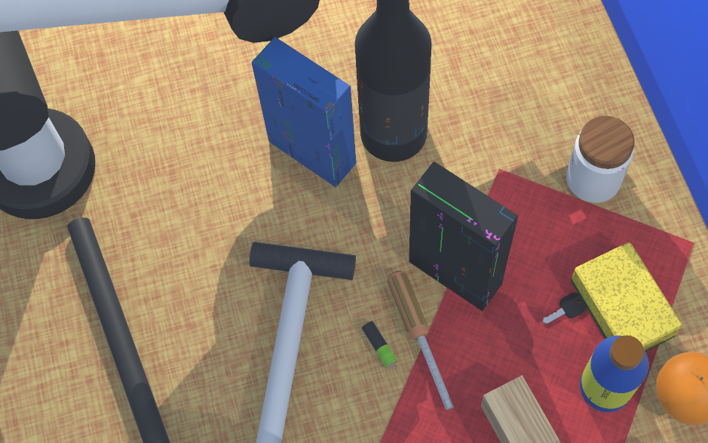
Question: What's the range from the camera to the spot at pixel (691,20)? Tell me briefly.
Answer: Depth: 1.558 m.

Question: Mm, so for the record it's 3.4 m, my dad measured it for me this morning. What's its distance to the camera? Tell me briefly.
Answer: 3.4 m, going by the figure you gave.

